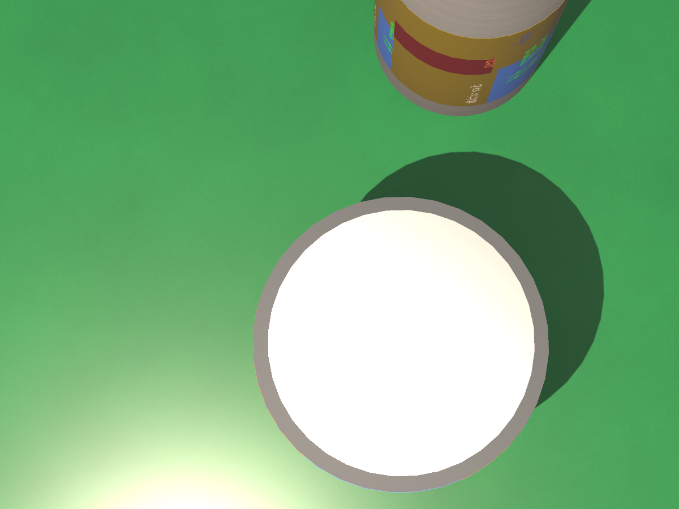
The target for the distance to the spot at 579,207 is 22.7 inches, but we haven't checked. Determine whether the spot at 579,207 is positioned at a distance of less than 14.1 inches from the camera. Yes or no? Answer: No
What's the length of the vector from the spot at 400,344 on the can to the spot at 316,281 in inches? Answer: Roughly 1 inch in a straight line.
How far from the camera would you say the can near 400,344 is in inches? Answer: Roughly 15.7 inches.
